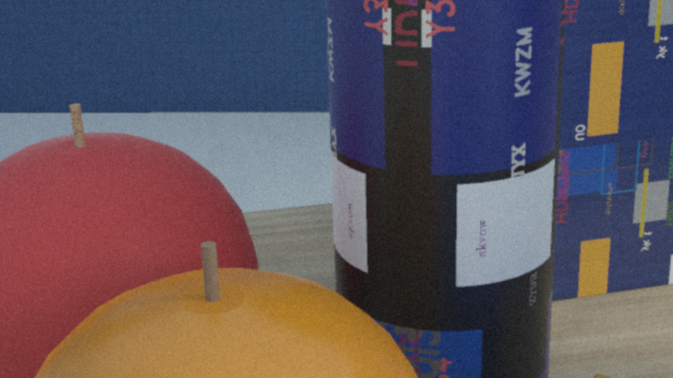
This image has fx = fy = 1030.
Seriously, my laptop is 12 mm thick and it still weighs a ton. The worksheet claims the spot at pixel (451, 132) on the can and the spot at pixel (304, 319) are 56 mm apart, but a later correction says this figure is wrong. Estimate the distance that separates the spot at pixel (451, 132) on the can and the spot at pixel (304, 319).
It comes to 61 mm.
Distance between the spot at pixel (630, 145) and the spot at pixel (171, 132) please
About 2188 mm.
